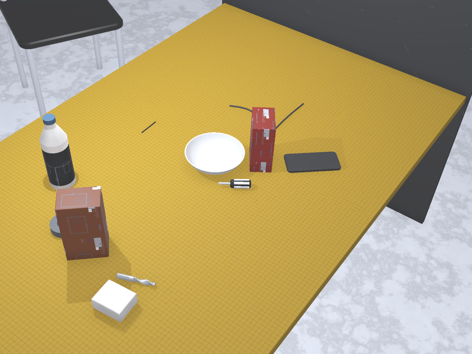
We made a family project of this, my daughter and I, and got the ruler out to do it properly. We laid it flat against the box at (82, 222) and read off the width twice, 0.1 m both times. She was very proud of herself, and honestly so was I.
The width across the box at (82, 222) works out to 0.1 m.
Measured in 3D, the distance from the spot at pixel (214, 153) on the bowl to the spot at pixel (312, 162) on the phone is 0.27 m.
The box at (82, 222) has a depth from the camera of 1.3 m.
